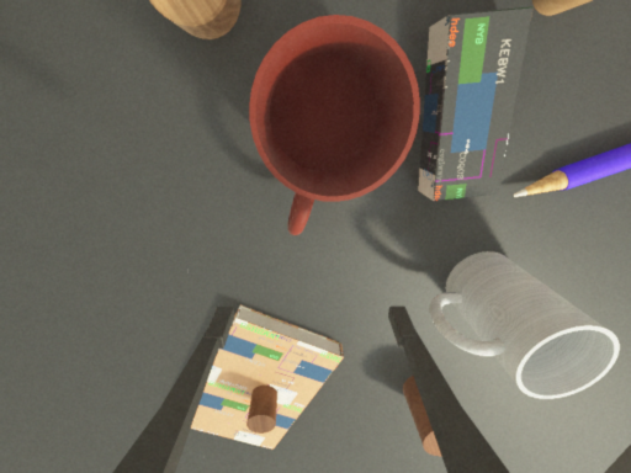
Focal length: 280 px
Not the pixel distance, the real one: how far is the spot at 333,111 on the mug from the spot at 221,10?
9cm
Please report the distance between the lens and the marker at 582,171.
22.3cm
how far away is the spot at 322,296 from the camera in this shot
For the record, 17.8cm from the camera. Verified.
17.8cm
